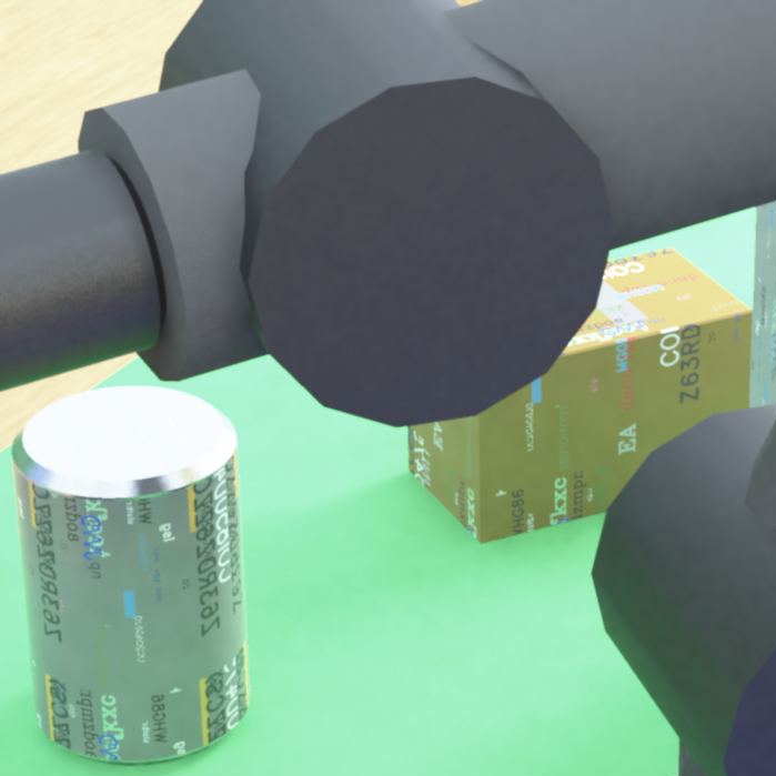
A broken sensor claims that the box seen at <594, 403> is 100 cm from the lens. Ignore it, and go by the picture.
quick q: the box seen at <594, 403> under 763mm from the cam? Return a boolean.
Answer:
False
